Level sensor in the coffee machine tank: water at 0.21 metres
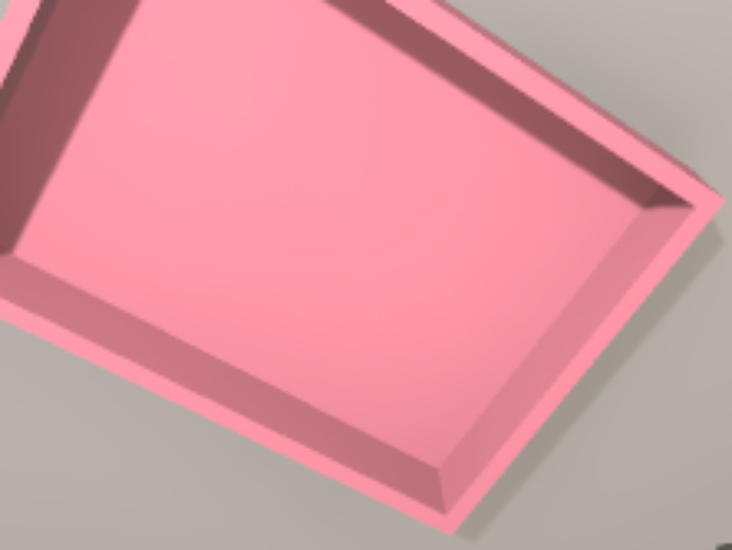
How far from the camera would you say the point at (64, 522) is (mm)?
About 264 millimeters
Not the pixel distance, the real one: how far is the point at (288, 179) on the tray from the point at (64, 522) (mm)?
About 116 millimeters
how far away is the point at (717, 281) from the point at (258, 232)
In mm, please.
About 114 millimeters
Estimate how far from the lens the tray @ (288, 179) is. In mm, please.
About 225 millimeters
